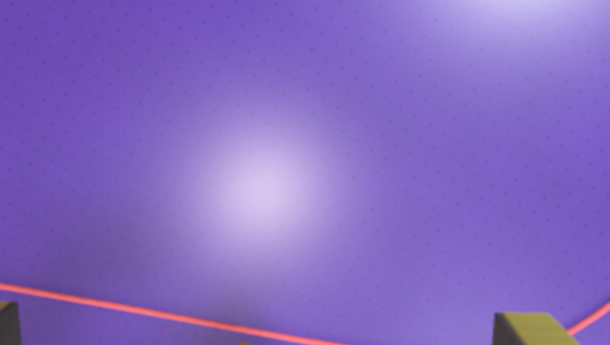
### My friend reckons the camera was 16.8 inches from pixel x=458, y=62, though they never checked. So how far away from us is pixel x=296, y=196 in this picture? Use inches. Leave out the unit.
10.8

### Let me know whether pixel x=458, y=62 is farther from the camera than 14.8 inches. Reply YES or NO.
NO

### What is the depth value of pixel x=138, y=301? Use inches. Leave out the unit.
11.6

